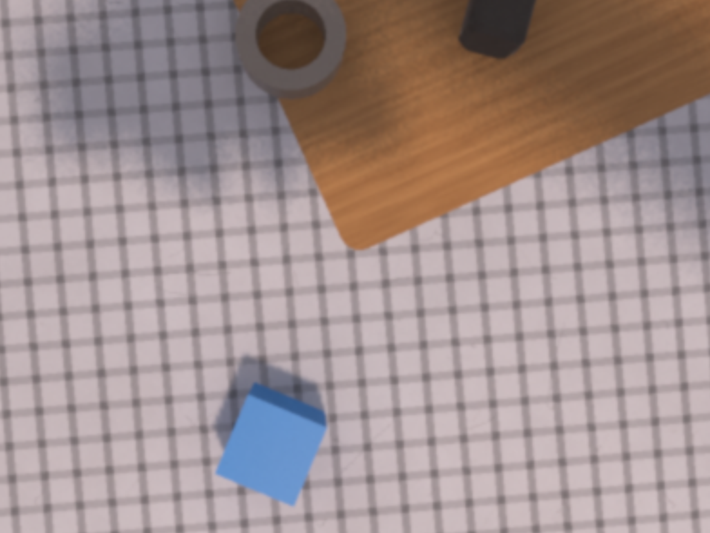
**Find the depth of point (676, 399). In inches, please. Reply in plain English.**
Relative to the camera, point (676, 399) sits at a depth of 15 inches.

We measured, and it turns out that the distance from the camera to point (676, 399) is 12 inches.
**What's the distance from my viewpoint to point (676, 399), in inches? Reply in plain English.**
The depth of point (676, 399) is 12 inches.

